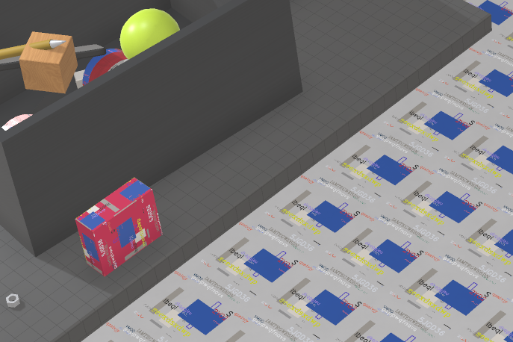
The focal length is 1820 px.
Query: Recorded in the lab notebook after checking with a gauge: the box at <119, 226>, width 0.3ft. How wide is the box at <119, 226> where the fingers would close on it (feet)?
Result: 0.3ft wide.
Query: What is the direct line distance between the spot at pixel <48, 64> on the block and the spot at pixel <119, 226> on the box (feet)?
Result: Straight line: 0.7ft.
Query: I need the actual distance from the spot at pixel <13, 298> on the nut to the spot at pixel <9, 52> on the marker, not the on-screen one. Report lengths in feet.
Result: Straight line: 0.9ft.
